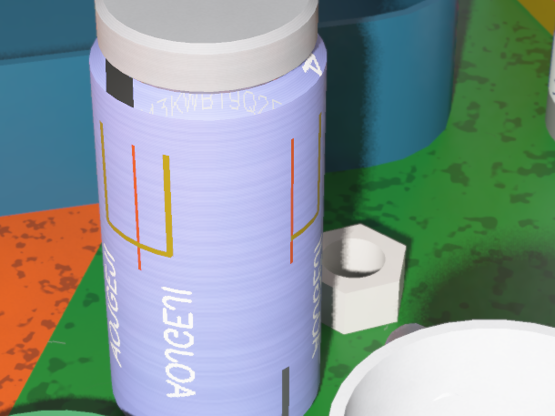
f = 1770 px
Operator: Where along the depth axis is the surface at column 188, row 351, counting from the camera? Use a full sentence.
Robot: The camera sees the surface at column 188, row 351 at a depth of 49.6 cm.
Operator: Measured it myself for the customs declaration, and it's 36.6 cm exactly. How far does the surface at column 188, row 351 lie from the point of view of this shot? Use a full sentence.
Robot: The z-distance from the camera to the surface at column 188, row 351 is 36.6 cm.
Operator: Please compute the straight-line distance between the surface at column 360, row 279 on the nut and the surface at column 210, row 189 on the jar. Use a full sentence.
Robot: The surface at column 360, row 279 on the nut and the surface at column 210, row 189 on the jar are 8.4 cm apart.
